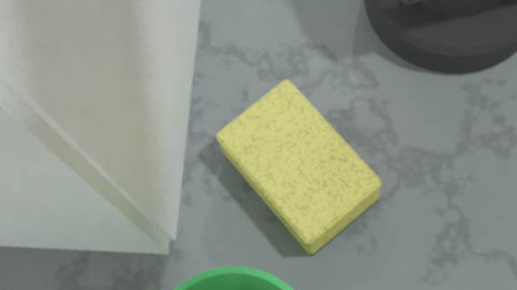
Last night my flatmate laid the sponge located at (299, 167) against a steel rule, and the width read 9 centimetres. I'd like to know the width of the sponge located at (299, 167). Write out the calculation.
Actual size ≈ 9.0 cm (your figure)
There's nothing to calculate: the width is 9.0 cm.
